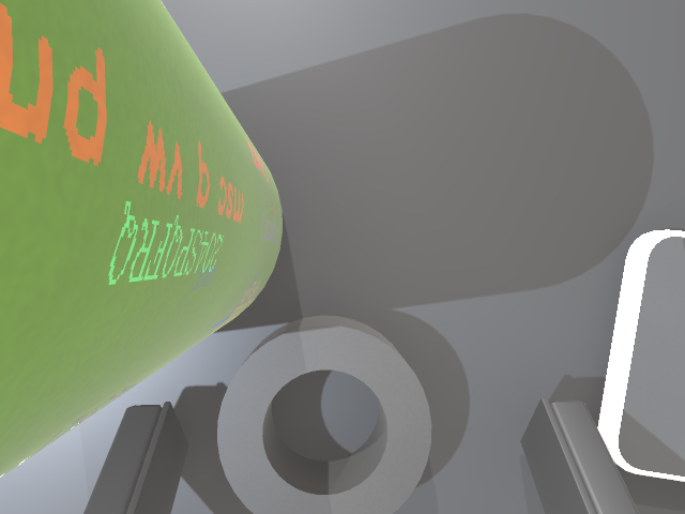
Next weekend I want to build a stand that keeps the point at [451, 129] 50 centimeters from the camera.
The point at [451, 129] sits 13 centimeters from the camera.
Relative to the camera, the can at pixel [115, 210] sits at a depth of 3 centimeters.
